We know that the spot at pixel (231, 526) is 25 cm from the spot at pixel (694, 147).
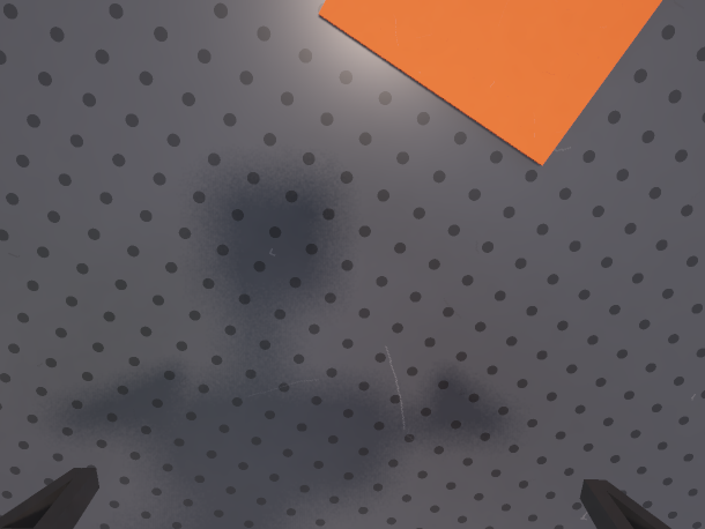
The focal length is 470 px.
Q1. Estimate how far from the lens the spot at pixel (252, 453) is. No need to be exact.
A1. Approximately 21 cm

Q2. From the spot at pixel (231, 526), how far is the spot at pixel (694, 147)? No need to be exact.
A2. 25 cm

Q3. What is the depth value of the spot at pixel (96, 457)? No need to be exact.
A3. Approximately 21 cm

